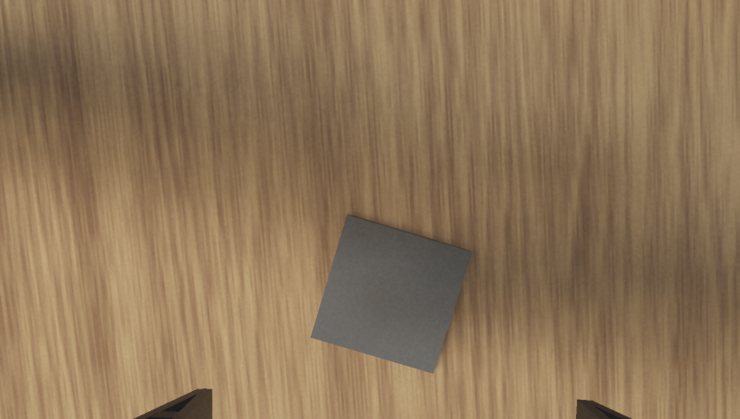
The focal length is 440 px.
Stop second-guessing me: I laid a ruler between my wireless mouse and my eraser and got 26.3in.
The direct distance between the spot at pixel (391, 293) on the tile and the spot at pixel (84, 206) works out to 6.8in.
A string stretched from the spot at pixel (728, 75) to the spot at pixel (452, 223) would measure 6.4in.
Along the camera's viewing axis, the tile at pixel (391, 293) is 9.2in out.
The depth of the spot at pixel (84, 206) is 9.4in.
